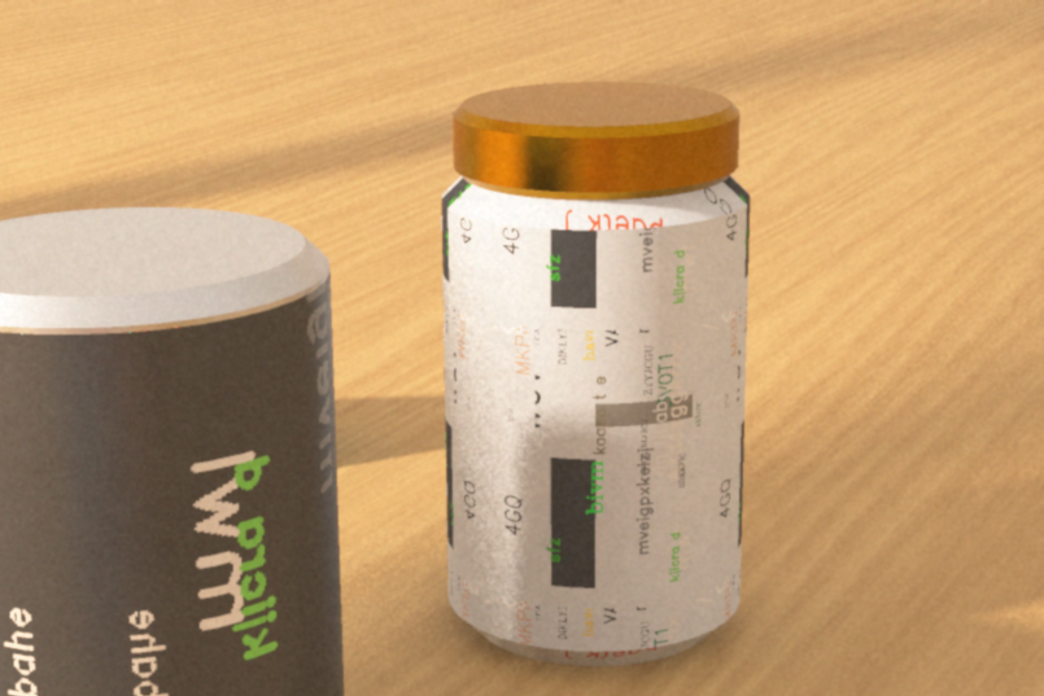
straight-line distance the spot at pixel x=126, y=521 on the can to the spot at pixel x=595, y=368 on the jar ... 0.13 m
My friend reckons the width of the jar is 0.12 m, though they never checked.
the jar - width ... 0.063 m
